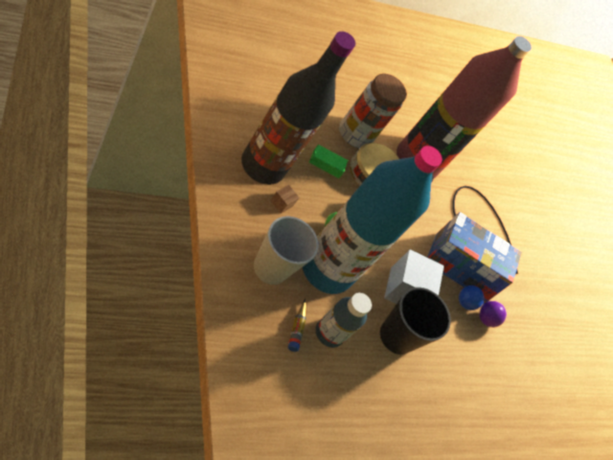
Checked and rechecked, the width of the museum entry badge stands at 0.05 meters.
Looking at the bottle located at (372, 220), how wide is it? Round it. Somewhere near 0.09 meters.
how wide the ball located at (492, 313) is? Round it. Just about 0.04 meters.
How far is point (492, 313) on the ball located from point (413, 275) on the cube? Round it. Straight line: 0.16 meters.
